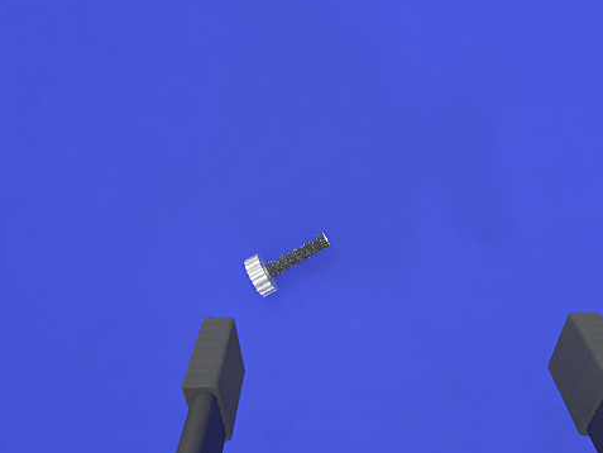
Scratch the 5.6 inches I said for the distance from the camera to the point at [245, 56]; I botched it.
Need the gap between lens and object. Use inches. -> 7.1 inches
